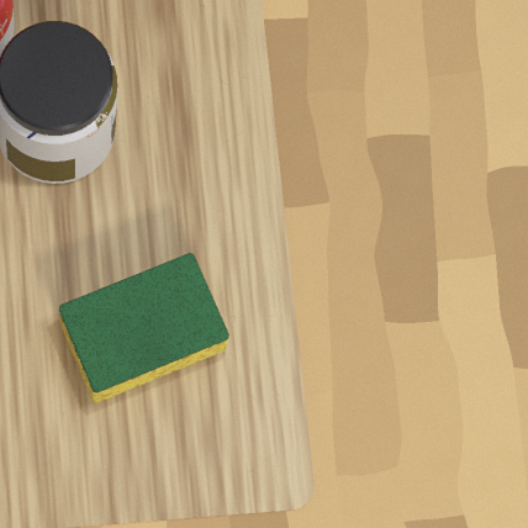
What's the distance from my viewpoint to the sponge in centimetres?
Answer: 174 centimetres
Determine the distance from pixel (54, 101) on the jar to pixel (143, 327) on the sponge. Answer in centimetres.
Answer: 16 centimetres
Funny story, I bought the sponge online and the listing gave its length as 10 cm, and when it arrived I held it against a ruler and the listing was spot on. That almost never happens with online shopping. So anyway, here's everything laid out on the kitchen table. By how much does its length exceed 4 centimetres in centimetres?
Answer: 6 centimetres
